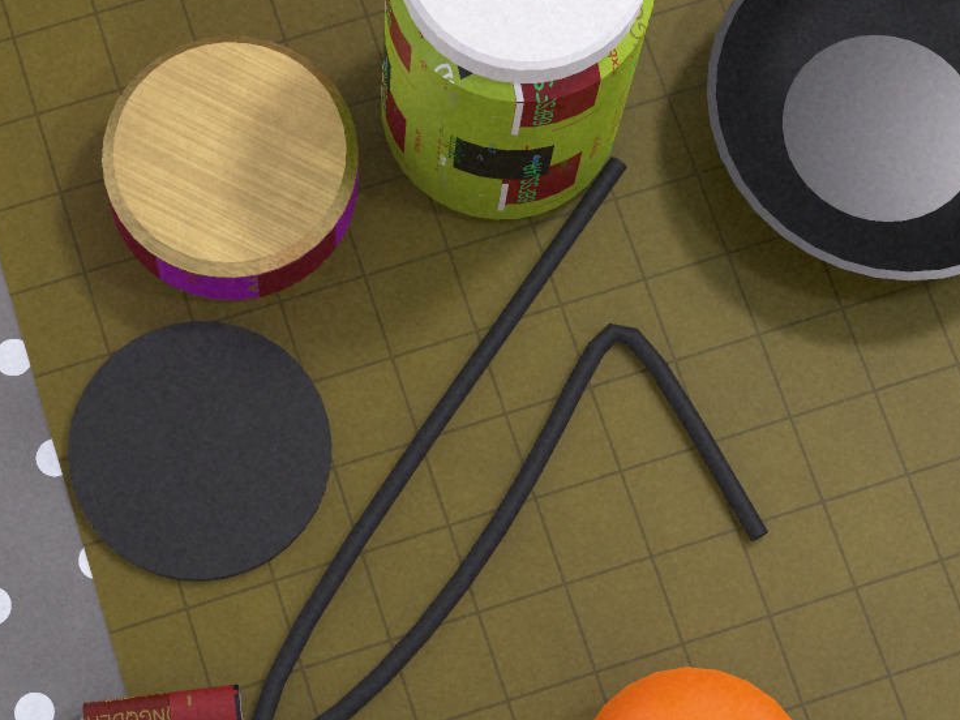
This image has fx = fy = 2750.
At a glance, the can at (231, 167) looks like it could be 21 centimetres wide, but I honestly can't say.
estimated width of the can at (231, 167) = 8.4 centimetres
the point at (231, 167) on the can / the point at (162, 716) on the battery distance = 17.9 centimetres
